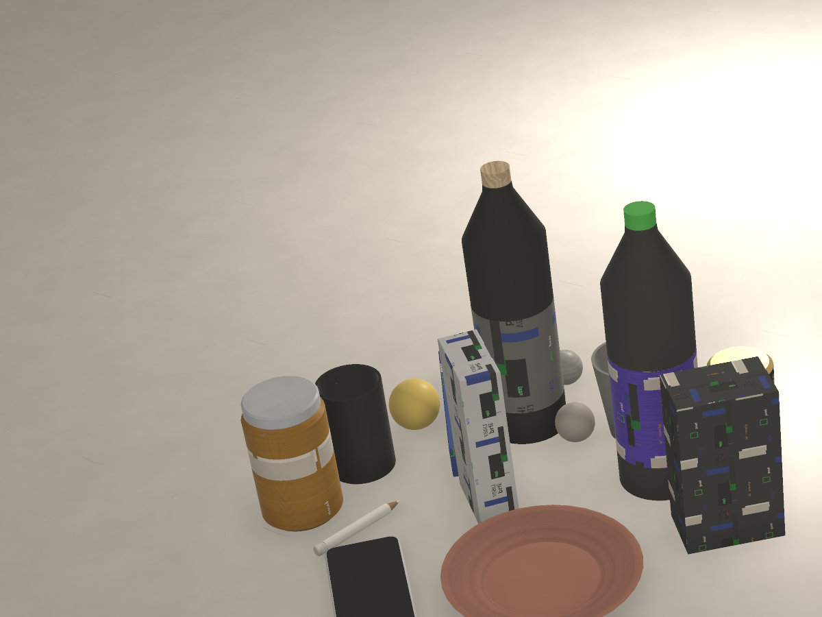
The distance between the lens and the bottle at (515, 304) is 1.84 m.
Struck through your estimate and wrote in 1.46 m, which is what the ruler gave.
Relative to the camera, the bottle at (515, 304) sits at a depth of 1.46 m.
